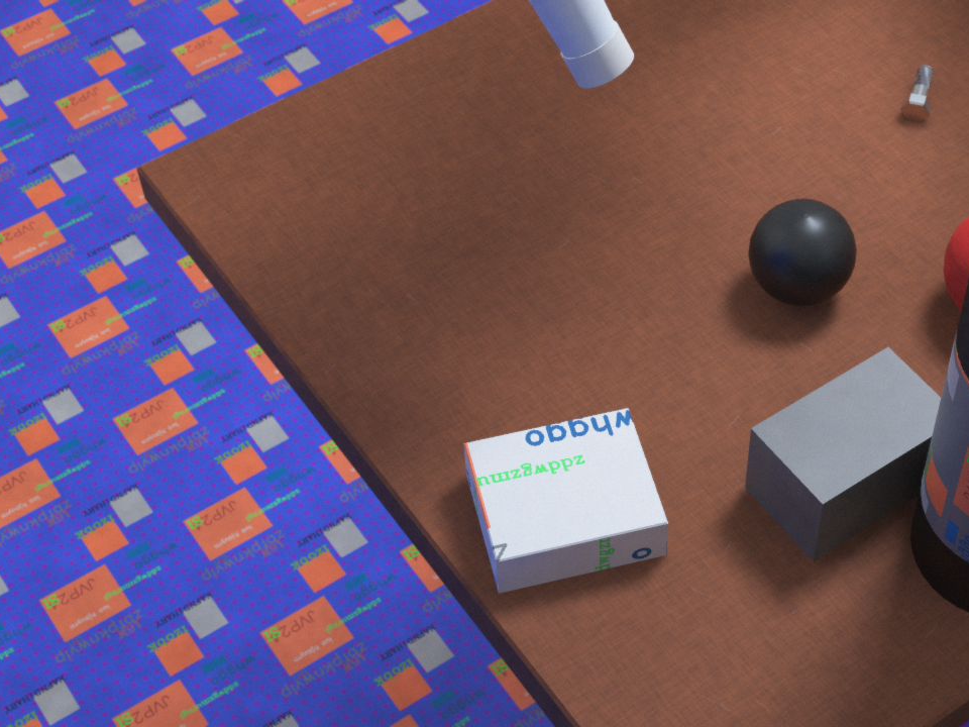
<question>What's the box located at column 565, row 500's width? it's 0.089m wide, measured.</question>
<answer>Using the given value, 0.089m.</answer>
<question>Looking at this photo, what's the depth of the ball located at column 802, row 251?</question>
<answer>0.997m.</answer>
